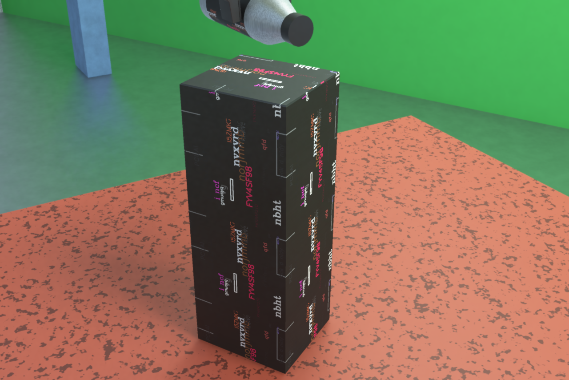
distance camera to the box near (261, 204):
42 centimetres
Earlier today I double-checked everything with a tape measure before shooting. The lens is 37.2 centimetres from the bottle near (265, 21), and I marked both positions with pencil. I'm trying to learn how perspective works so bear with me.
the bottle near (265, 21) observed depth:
37.2 centimetres
